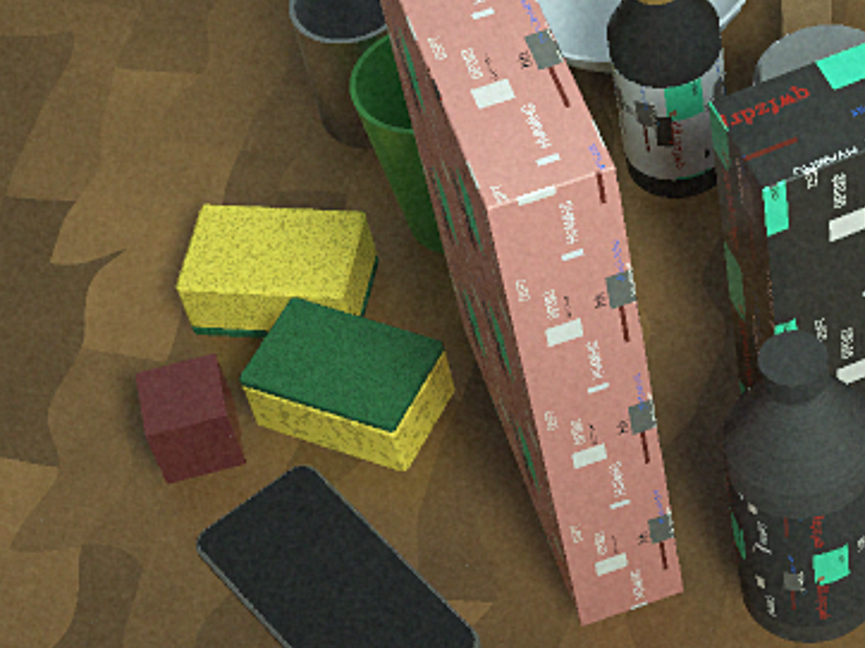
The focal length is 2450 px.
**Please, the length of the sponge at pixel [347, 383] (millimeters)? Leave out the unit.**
99

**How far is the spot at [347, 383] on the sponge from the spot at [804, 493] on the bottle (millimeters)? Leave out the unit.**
282

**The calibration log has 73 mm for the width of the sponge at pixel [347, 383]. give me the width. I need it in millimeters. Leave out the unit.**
73

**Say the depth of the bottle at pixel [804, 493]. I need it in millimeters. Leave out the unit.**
1158

